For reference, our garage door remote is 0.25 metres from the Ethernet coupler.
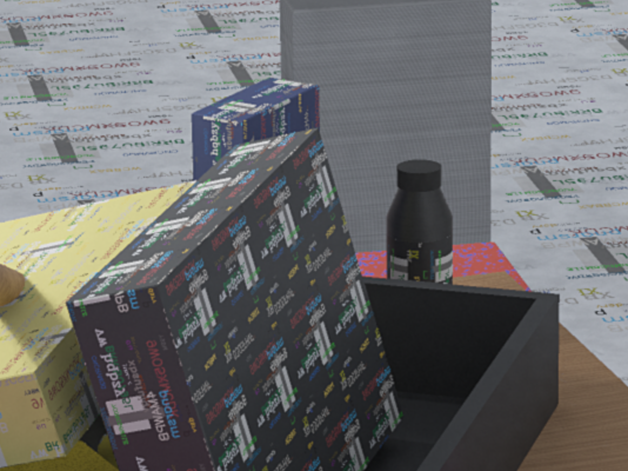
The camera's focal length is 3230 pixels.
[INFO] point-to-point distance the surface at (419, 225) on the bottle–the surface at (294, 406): 0.34 metres
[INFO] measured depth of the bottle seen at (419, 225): 2.14 metres
